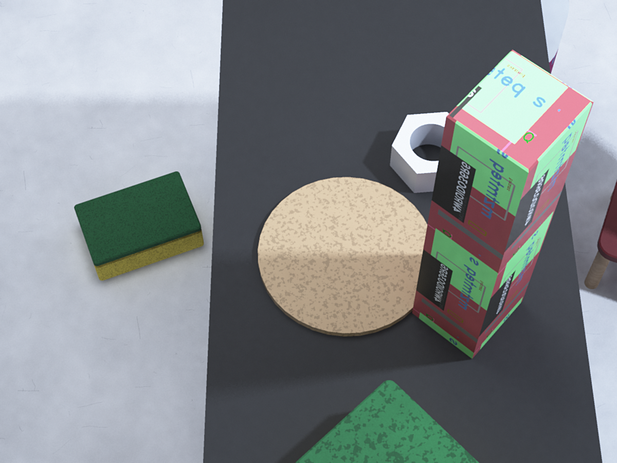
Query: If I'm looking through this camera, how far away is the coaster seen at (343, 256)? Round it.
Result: ~24 inches
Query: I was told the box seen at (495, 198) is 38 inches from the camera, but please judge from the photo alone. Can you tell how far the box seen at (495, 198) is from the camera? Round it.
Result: ~18 inches
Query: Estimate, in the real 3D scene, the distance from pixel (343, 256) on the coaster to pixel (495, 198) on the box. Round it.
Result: ~6 inches
